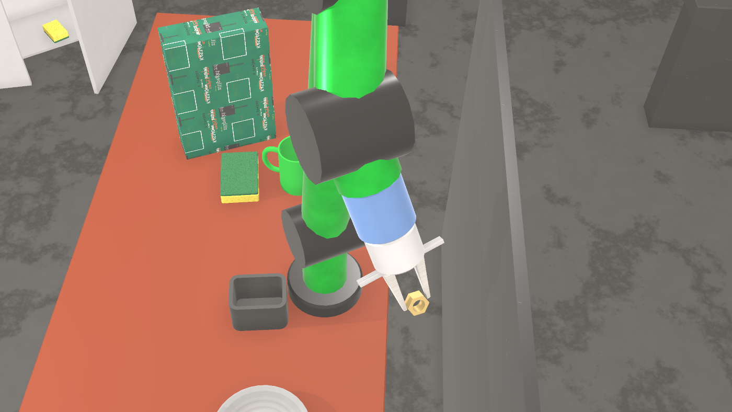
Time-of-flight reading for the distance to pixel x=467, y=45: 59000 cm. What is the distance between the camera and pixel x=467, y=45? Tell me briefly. That 59000 cm doesn't fit this picture. I'd estimate 321.6 cm.
